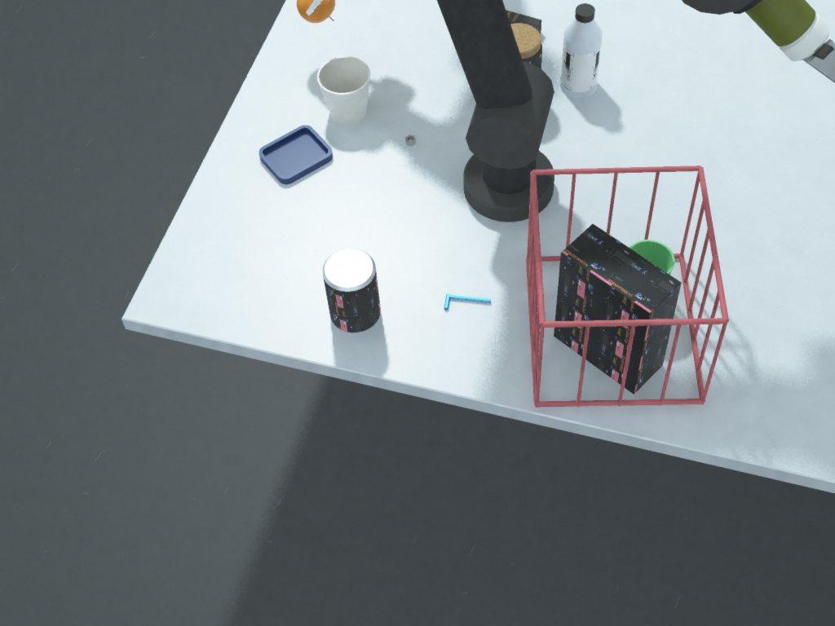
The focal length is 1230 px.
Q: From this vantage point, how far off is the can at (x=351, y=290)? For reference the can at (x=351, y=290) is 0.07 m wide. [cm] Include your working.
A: Physical span ≈ 7.0 cm (from the question)
Edges: (326, 294), (377, 286)
Span in the image = √((377 − 326)² + (294 − 286)²) = 52 px
Depth = focal length × physical span / span in the image = 1230 × 7.0 / 52 = 165.6 cm
